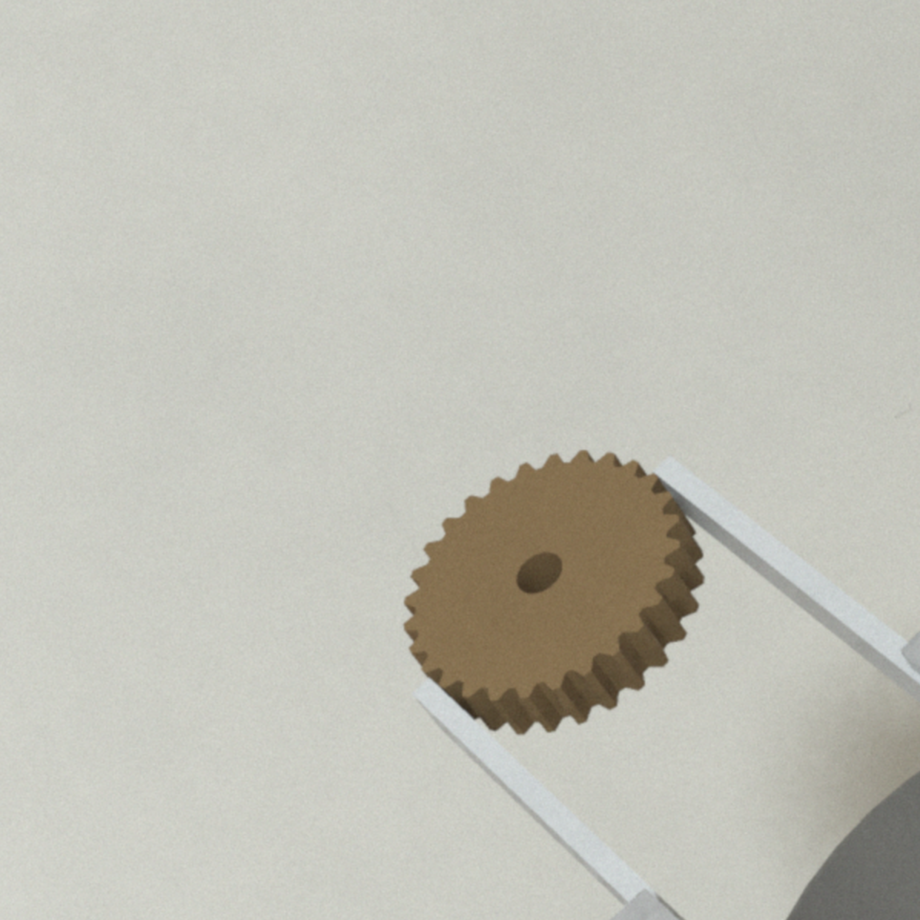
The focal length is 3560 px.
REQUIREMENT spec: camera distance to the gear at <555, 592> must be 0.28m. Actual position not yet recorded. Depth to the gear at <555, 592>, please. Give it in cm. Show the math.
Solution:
True size ≈ 4.6 cm
Edge pixels: (432, 679), (678, 505)
Size in the image = √((678 − 432)² + (679 − 505)²) = 301 px
Depth = focal length × true size / size in the image = 3560 × 4.6 / 301 = 54.4 cm
